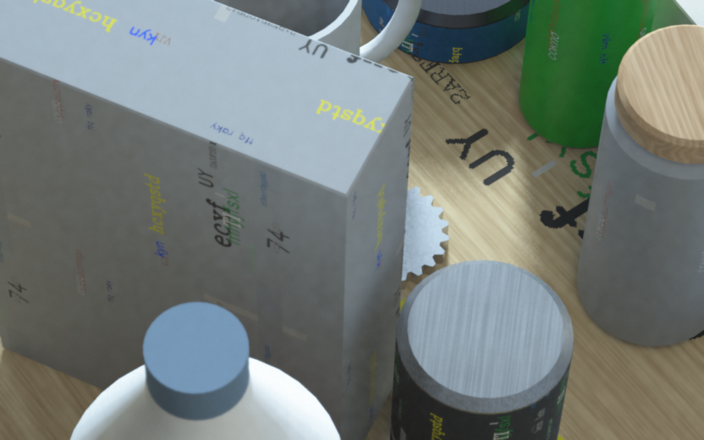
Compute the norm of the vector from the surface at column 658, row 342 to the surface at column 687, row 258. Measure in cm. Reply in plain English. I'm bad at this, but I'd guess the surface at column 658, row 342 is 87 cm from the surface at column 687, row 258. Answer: approx 6.5 cm
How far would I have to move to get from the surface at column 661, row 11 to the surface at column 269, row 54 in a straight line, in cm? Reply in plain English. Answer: About 28.7 cm.
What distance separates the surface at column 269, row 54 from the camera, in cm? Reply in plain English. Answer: 91 cm, roughly.
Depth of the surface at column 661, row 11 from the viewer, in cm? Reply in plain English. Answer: The camera is 114.2 cm from the surface at column 661, row 11.
